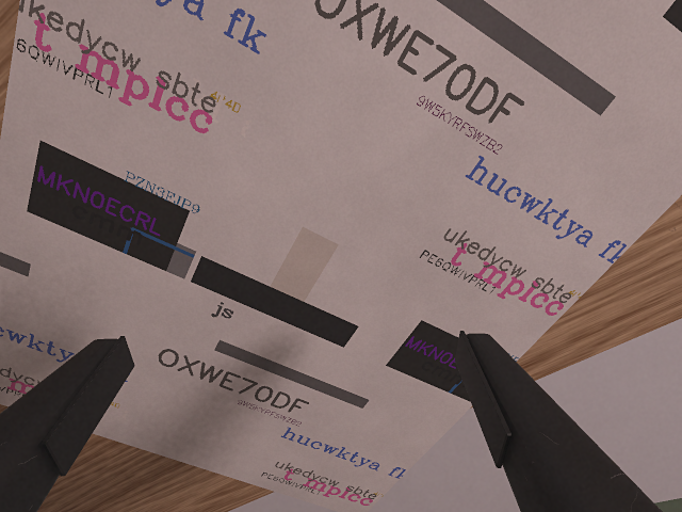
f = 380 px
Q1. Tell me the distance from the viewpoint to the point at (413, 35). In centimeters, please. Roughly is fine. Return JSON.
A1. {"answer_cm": 11}

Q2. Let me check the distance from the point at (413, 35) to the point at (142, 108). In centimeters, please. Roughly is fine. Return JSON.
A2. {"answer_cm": 9}

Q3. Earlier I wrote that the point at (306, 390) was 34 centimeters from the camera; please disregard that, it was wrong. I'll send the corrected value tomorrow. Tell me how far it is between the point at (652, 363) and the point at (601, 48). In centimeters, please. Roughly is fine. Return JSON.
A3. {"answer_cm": 14}

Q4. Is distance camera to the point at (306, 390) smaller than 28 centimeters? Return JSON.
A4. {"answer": true}

